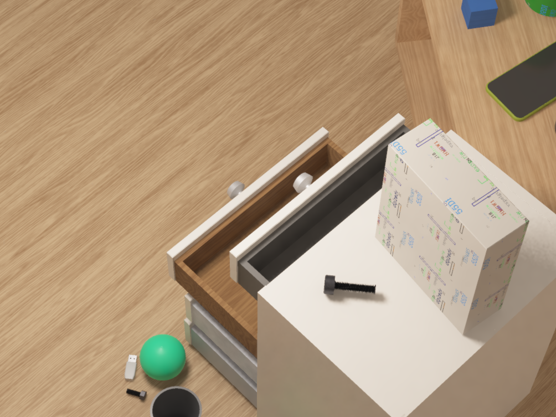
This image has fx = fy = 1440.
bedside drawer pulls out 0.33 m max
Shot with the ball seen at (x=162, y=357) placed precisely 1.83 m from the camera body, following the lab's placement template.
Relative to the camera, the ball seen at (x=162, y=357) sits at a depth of 1.83 m.
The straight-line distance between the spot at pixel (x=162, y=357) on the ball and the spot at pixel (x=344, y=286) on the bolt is 0.41 m.
